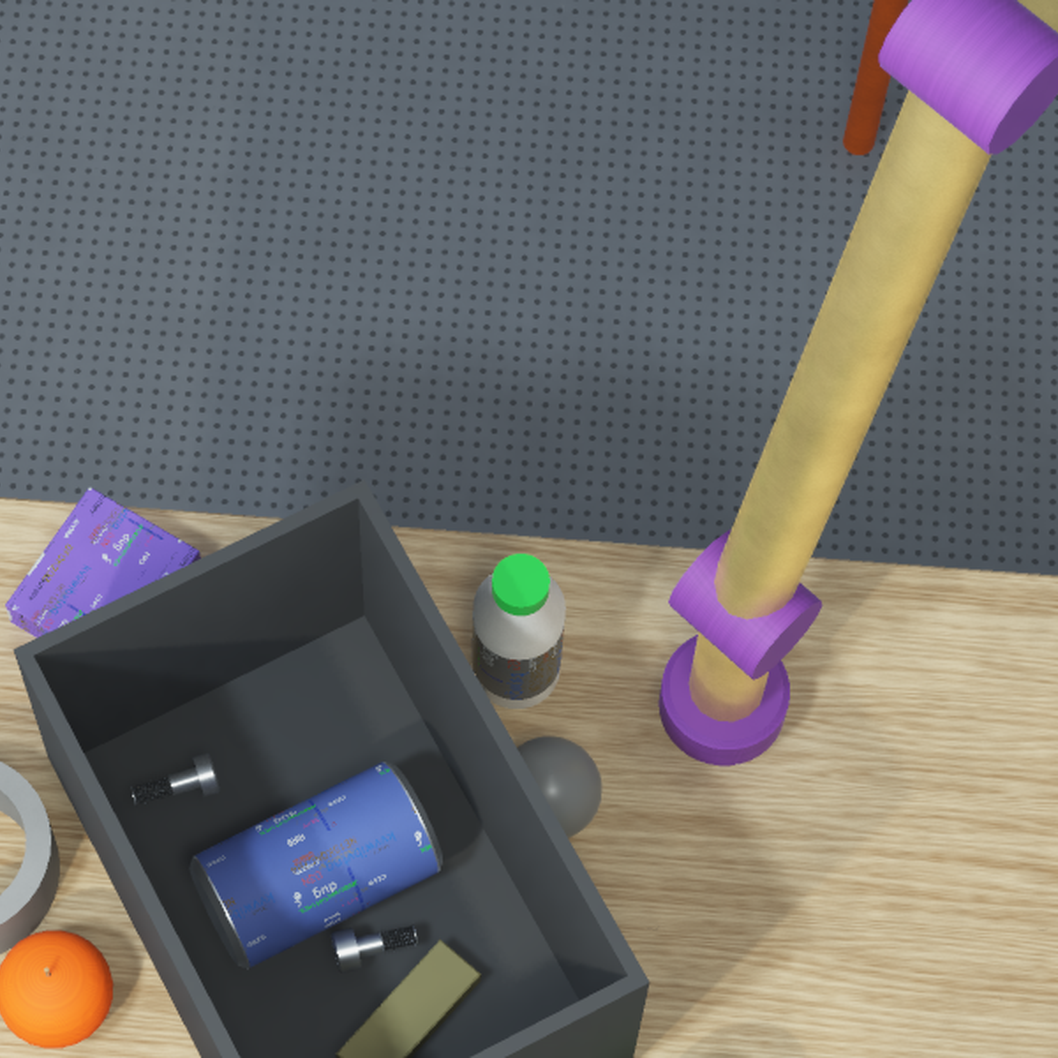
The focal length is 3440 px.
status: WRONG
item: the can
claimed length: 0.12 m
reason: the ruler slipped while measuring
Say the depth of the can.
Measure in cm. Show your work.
Actual size ≈ 12.5 cm
Edges: (210, 917), (423, 811)
Size in the image = √((423 - 210)² + (917 - 811)²) = 238 px
Distance = focal length × actual size / size in the image = 3440 × 12.5 / 238 = 180.7 cm
